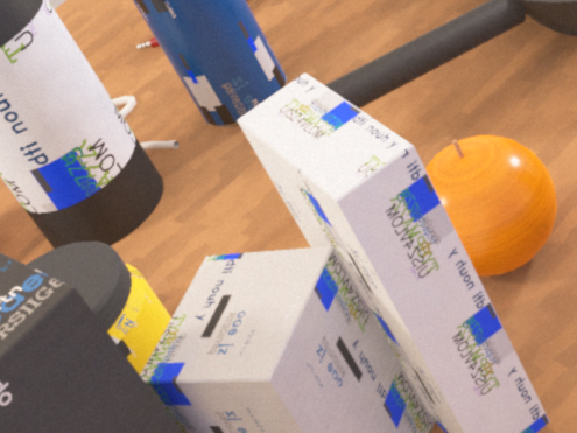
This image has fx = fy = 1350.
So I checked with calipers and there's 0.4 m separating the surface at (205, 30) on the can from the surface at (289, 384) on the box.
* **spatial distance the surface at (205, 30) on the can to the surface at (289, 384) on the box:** 0.4 m.
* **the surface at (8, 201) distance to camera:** 0.999 m.
